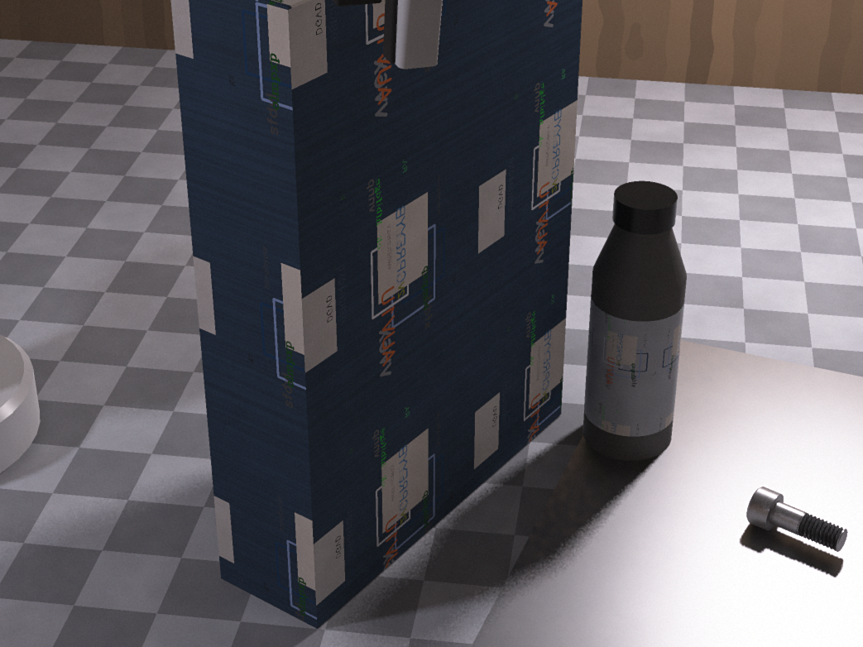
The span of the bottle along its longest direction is 14.4 cm.
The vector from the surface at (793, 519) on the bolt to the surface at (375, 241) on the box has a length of 24.9 cm.
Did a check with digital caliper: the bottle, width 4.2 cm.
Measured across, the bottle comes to 4.2 cm.
